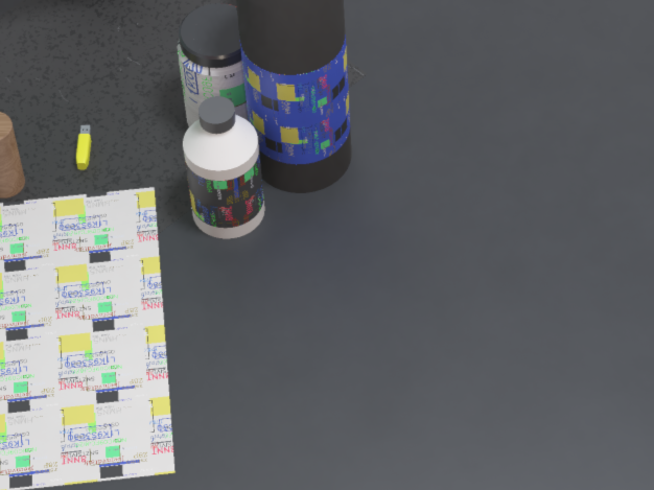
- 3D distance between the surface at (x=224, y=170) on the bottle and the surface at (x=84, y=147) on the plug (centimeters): 18
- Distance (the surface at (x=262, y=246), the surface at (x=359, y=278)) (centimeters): 9
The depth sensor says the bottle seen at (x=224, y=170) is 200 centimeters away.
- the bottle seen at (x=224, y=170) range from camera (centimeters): 200
